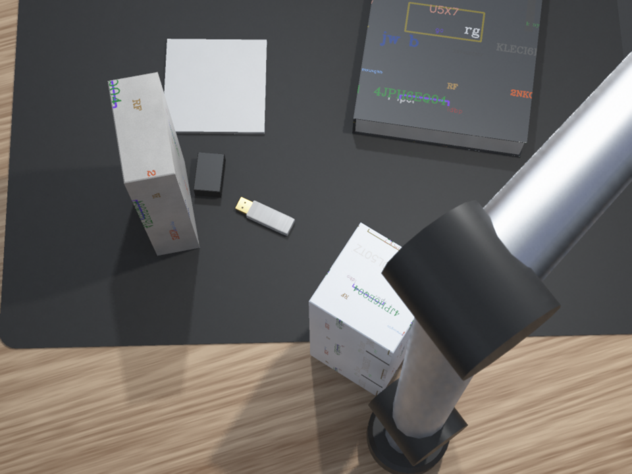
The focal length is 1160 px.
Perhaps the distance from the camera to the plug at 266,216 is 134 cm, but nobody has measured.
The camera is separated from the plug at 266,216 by 104 cm.
